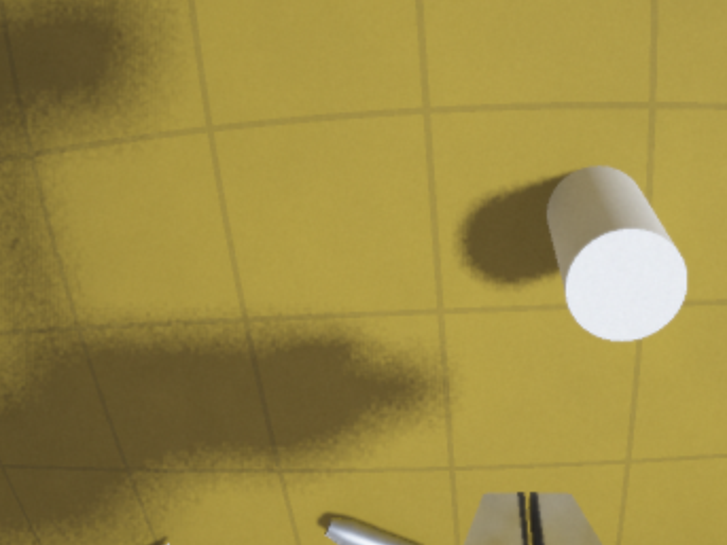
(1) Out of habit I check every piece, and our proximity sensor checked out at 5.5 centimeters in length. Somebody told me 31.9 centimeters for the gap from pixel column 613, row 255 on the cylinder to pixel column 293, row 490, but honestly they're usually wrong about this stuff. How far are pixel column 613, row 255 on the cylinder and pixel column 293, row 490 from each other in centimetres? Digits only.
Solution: 15.1
